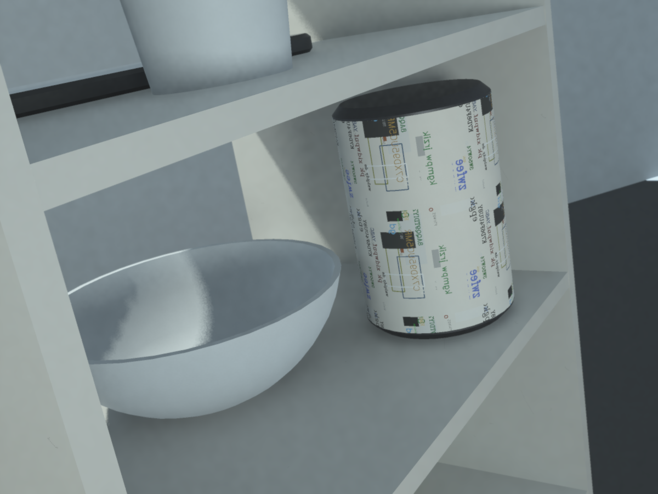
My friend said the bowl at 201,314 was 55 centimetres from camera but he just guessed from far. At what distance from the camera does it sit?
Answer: 40.1 centimetres
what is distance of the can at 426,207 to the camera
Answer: 33.6 centimetres
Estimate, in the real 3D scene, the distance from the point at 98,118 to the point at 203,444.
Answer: 15 centimetres
